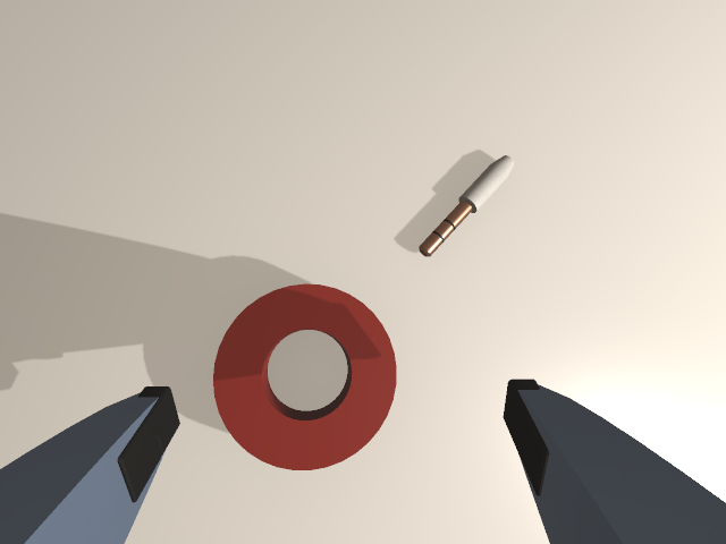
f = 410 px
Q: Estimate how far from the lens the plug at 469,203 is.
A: I'd estimate 176 mm.
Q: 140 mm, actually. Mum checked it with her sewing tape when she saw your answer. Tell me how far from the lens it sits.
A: The stated value is 140 mm.
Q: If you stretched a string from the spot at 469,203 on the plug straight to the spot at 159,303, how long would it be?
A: It comes to 106 mm.
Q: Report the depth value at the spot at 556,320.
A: The depth is 144 mm.
